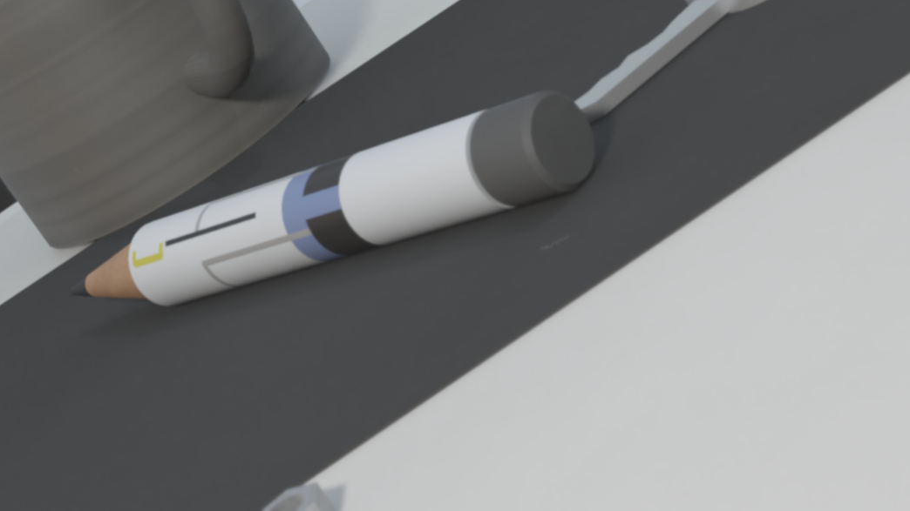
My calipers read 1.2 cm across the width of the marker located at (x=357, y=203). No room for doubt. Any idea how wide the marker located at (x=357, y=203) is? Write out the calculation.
Physical size = 1.2 cm (as stated)
So the width is 1.2 cm.
